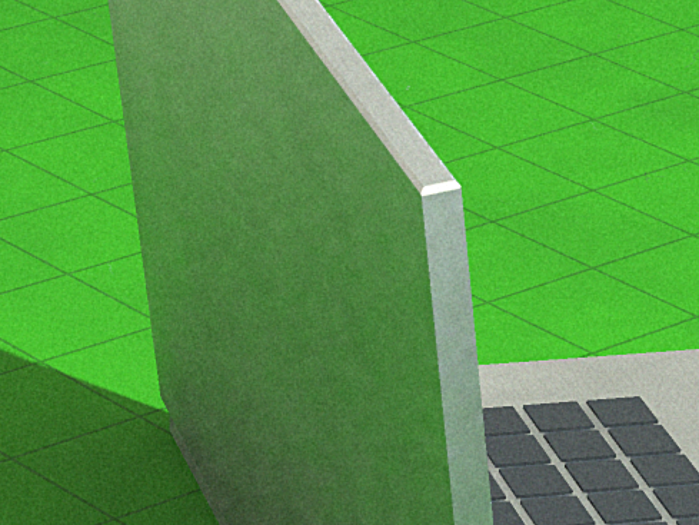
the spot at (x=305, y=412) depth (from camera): 95.1 cm.
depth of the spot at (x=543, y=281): 127.2 cm.
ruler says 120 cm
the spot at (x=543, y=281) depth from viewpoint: 120 cm.
